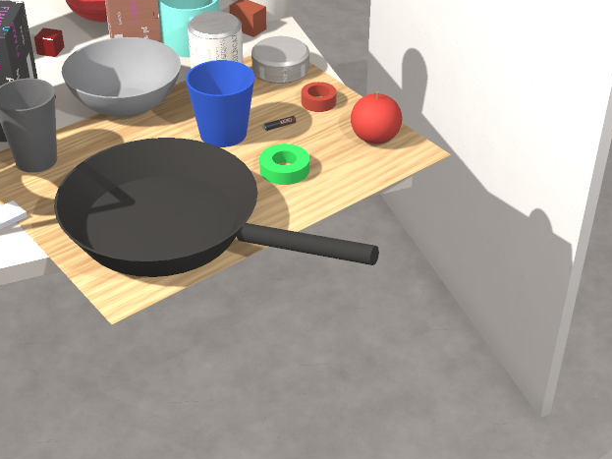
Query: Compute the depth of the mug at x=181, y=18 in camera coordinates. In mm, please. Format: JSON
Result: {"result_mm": 1559}
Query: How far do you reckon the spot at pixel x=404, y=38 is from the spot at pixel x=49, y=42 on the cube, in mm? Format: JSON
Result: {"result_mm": 717}
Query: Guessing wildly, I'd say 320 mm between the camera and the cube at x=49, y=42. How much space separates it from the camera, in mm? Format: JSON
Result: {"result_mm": 1584}
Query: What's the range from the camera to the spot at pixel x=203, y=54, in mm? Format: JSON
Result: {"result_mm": 1449}
